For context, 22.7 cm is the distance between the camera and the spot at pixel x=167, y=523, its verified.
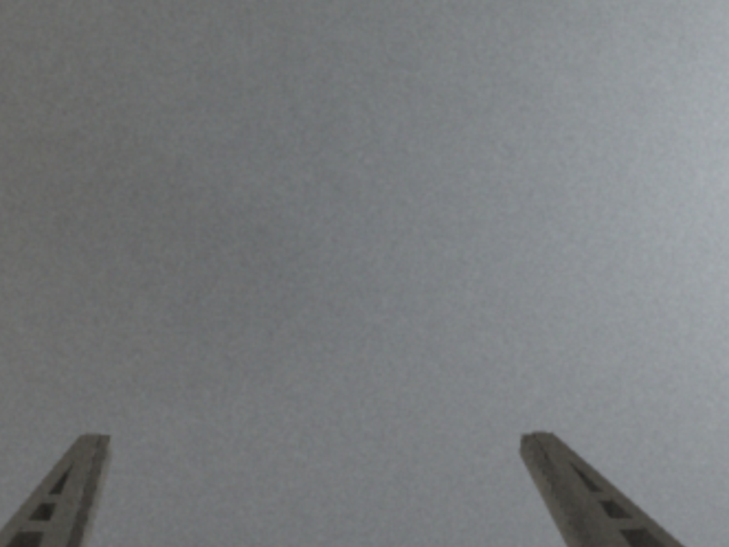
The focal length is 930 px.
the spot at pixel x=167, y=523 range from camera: 22.7 cm
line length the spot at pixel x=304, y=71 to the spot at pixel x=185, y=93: 2.4 cm
